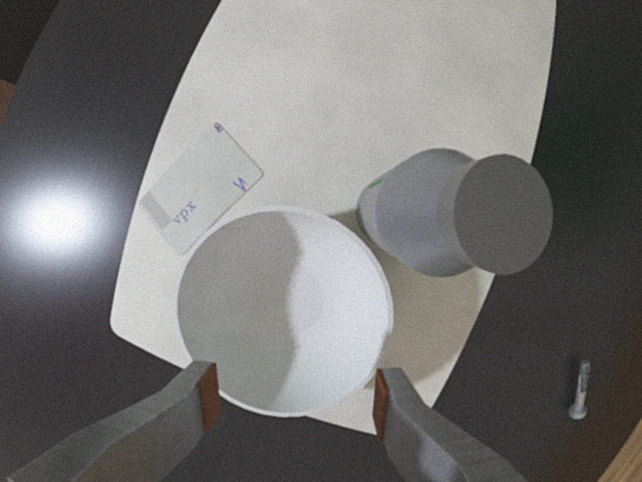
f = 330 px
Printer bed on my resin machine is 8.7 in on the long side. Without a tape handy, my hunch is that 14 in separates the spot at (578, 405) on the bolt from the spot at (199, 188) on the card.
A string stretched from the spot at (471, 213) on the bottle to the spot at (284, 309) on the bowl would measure 6.8 in.
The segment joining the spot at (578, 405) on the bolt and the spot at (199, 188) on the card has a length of 15.2 in.
